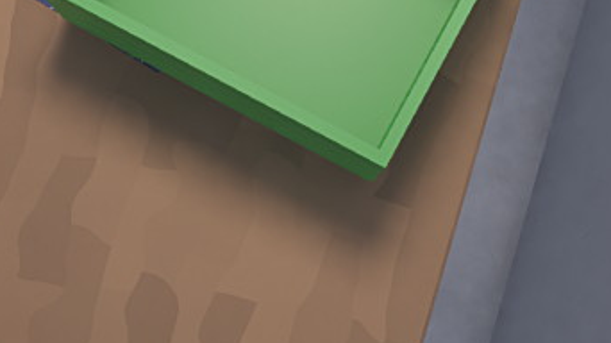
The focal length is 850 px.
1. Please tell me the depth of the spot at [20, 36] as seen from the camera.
0.424 m
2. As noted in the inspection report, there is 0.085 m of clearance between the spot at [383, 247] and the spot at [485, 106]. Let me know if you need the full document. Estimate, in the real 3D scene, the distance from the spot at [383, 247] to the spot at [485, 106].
0.085 m
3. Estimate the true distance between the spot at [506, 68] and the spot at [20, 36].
1.041 m
